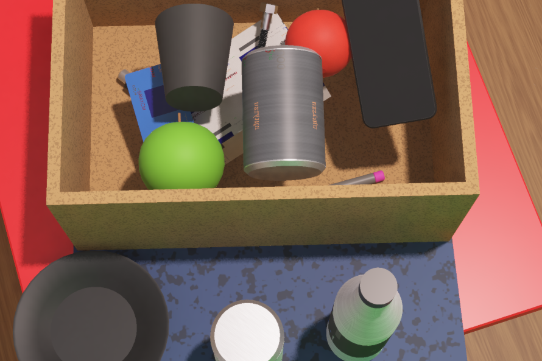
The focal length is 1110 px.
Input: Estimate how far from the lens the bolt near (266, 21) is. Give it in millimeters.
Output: 1104 millimetres
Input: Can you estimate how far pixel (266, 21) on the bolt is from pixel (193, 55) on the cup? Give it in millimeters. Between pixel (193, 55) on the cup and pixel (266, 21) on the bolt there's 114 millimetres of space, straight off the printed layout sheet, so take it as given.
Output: 114 millimetres
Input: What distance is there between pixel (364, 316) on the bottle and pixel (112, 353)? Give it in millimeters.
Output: 310 millimetres
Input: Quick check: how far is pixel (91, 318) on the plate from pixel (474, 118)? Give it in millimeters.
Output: 479 millimetres
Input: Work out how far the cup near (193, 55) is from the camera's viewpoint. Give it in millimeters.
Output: 1099 millimetres
